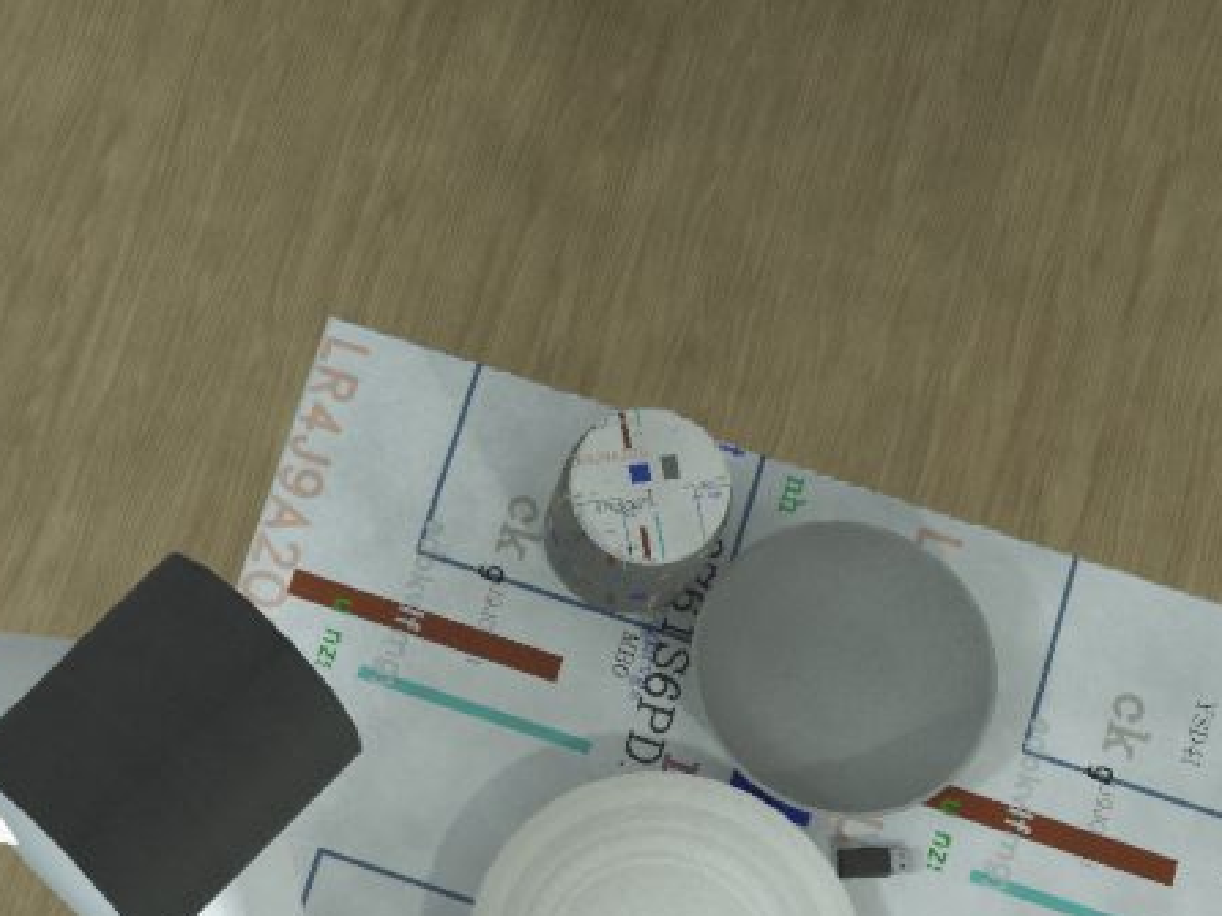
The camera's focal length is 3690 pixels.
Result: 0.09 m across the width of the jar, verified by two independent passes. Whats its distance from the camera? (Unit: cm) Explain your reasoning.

Physical size ≈ 9.0 cm (given)
Opposite edges: (561, 472), (713, 548)
Size in the image = √((713 − 561)² + (548 − 472)²) = 170 px
Depth = focal length × physical size / size in the image = 3690 × 9.0 / 170 = 195.4 cm
